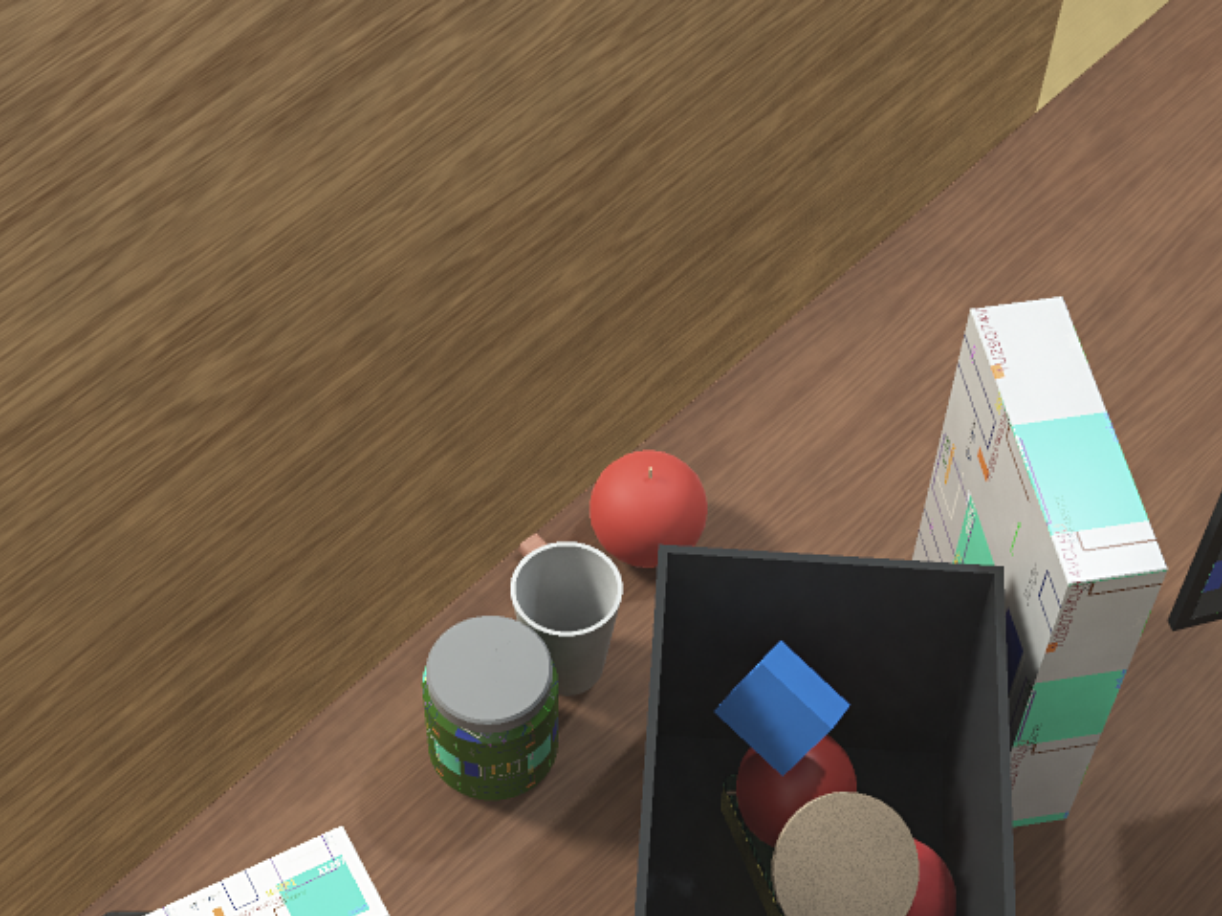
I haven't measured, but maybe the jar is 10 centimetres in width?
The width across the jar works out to 8 centimetres.
